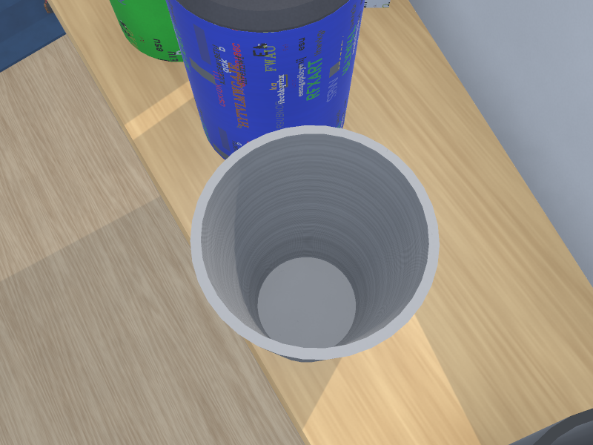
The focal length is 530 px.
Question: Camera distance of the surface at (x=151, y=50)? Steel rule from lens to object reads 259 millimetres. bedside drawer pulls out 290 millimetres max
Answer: 259 millimetres

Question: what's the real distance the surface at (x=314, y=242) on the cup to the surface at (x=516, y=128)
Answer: 106 millimetres

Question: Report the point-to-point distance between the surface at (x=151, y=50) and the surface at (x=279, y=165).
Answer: 132 millimetres

